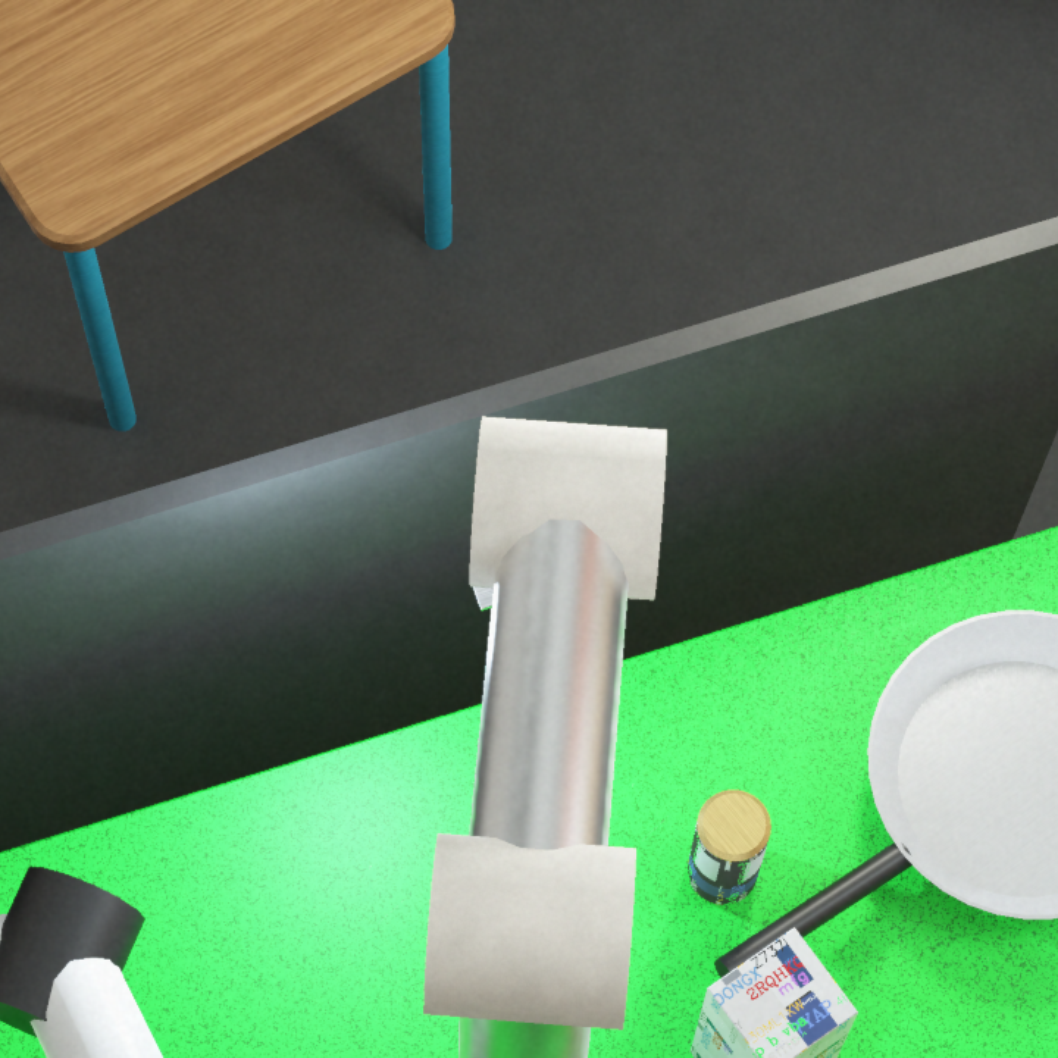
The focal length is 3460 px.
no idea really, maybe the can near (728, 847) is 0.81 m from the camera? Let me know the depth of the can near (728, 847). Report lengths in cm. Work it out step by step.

Actual span ≈ 5.0 cm
Edges: (694, 838), (762, 855)
Span in pixels = sqrt((762 - 694)^2 + (855 - 838)^2) = 70 px
Depth = focal length * actual span / span in pixels = 3460 * 5.0 / 70 = 247.1 cm
